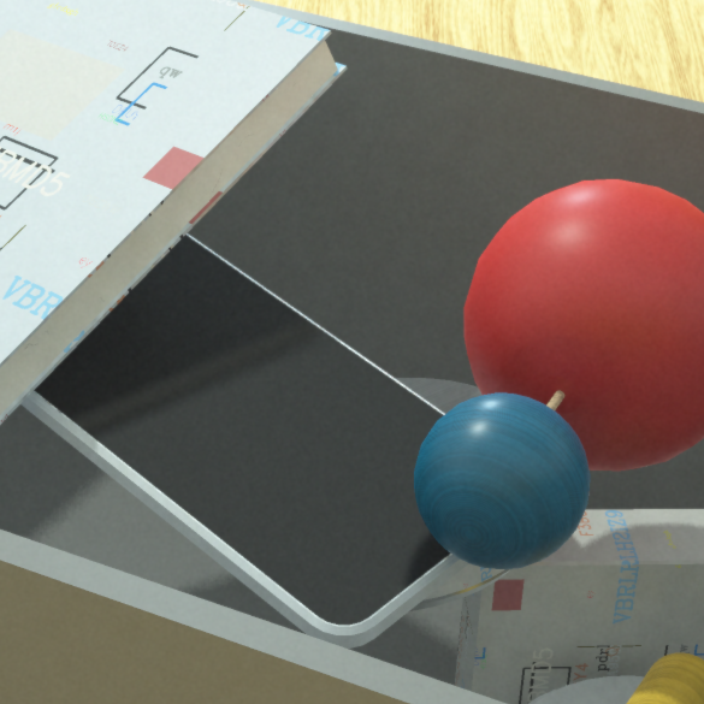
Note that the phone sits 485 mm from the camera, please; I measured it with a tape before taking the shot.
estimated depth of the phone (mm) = 485
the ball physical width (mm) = 39
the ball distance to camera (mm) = 434
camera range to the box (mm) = 536
